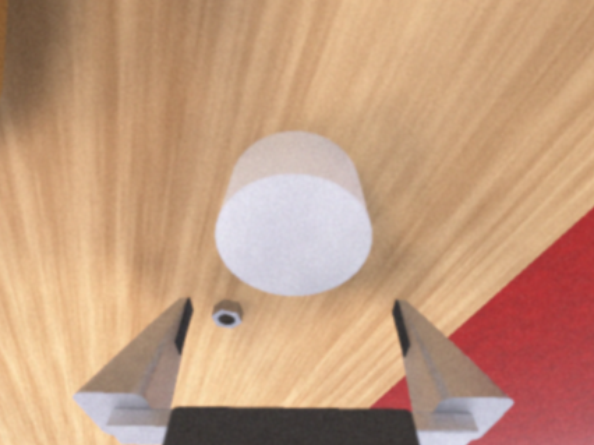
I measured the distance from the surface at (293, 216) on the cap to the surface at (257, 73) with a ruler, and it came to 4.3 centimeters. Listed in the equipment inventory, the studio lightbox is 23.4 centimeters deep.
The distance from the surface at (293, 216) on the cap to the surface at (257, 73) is 4.3 centimeters.
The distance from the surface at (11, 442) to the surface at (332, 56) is 38.4 centimeters.
